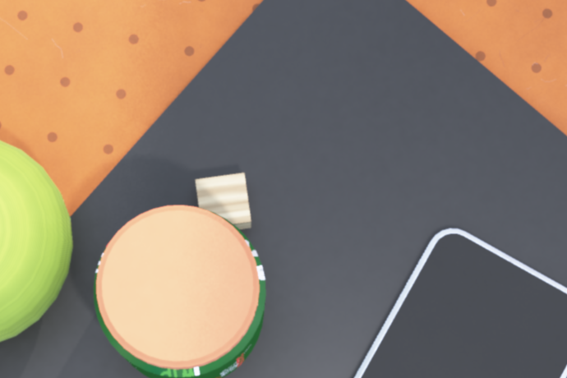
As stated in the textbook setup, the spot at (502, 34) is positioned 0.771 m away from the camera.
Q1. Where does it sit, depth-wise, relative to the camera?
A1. 0.771 m

